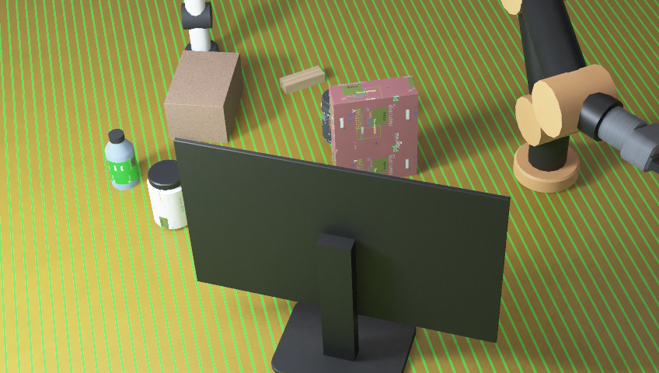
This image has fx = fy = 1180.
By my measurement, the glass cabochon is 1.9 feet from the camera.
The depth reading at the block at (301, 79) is 8 feet.
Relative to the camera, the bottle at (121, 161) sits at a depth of 7 feet.
